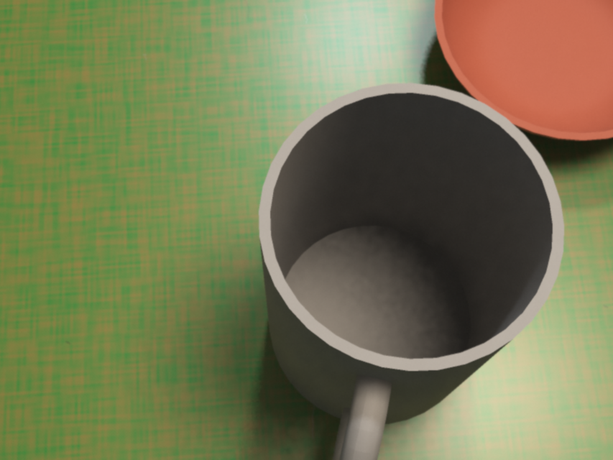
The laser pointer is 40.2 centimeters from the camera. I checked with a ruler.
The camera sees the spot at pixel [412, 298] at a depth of 33.6 centimeters.
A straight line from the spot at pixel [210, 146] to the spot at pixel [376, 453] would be 17.2 centimeters long.
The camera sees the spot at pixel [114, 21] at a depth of 37.9 centimeters.
